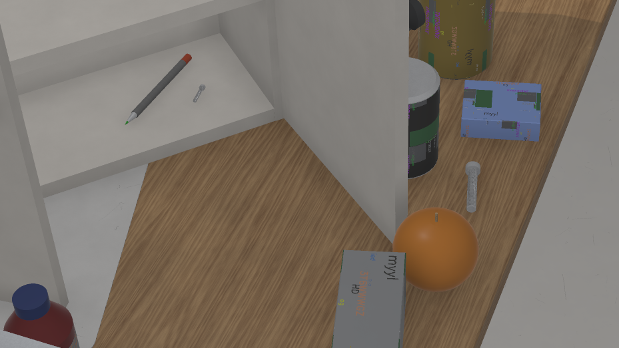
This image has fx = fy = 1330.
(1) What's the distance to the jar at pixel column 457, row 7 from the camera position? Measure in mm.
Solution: 1429 mm
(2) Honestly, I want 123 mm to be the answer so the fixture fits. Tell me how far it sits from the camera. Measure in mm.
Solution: 1429 mm
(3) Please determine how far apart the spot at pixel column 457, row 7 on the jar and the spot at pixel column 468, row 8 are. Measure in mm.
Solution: 13 mm
